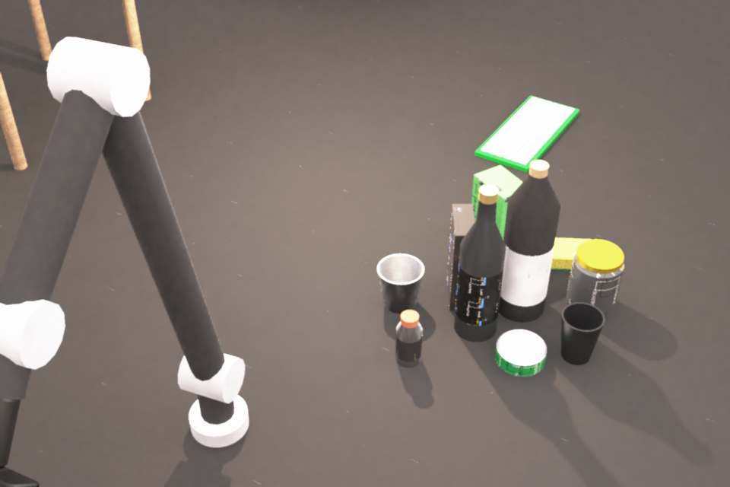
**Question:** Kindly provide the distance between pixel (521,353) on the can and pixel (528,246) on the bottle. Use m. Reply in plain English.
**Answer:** My estimate is 0.2 m.

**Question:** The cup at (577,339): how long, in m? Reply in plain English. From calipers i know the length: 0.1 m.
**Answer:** 0.1 m end to end.

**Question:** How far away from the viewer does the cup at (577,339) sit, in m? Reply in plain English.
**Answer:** 1.4 m.

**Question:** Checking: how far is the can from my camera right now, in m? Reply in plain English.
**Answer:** The camera is 1.5 m from the can.

